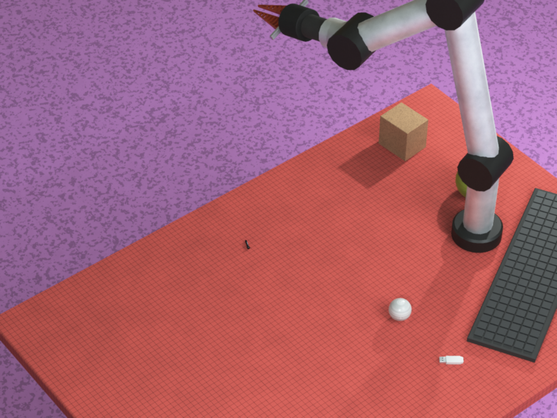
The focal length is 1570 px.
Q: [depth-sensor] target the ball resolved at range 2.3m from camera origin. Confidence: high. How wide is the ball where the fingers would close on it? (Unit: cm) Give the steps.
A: Depth = 230.0 cm (given)
Endpoints: (388, 309), (411, 309)
Span in pixels = 411 - 388 = 23 px
True span = depth · span in pixels / focal length = 230.0 · 23 / 1570 = 3.4 cm
